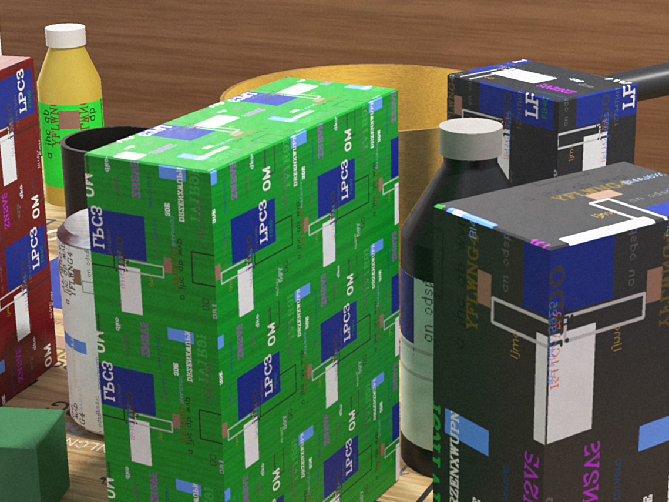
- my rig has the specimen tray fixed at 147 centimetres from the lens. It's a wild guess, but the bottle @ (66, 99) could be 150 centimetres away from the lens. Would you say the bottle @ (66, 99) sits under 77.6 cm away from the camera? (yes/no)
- No.
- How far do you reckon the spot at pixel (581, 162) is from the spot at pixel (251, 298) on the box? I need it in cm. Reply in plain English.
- ~27.3 cm
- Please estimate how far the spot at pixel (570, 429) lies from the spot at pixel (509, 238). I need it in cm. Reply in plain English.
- That's roughly 7.6 cm.
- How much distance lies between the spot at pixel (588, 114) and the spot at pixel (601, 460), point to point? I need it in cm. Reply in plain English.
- Straight line: 27.8 cm.
